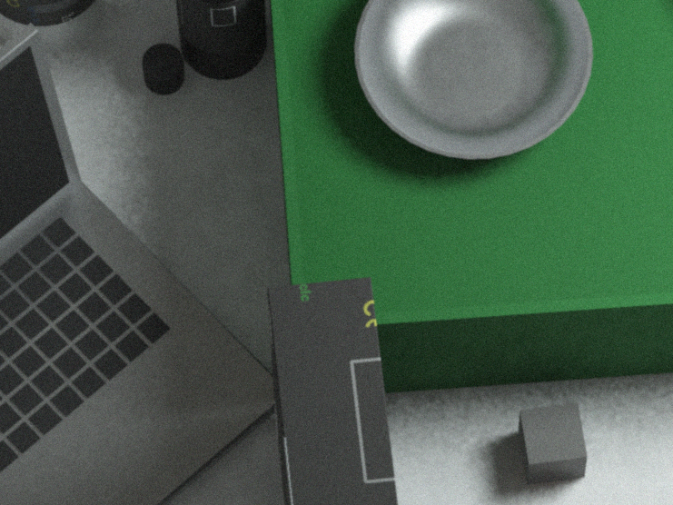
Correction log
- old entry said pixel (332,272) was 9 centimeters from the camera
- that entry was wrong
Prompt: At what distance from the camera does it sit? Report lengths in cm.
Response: The depth of pixel (332,272) is 275 centimeters.

